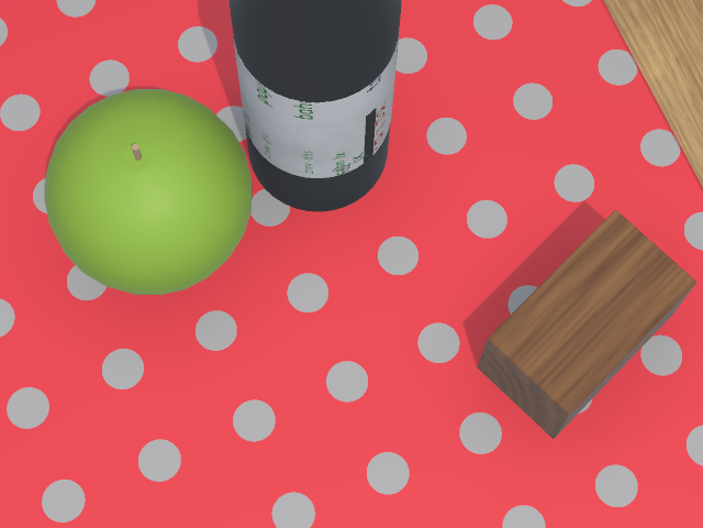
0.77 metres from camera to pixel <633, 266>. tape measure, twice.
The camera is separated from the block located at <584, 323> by 0.761 metres.
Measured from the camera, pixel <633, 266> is 0.77 metres away.
